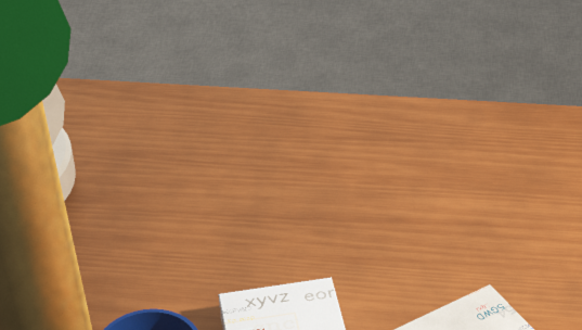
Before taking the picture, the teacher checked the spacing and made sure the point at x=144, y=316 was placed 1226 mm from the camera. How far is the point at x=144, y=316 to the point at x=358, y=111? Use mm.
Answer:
approx. 458 mm
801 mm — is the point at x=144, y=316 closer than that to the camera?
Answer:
no
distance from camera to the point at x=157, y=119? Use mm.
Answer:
approx. 1598 mm
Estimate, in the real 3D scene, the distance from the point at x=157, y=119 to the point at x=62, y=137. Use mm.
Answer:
approx. 124 mm
